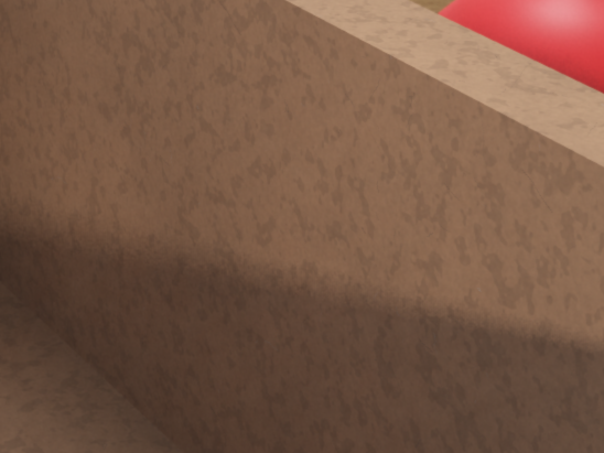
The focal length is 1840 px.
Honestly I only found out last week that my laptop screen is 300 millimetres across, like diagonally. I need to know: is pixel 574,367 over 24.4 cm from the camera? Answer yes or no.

No

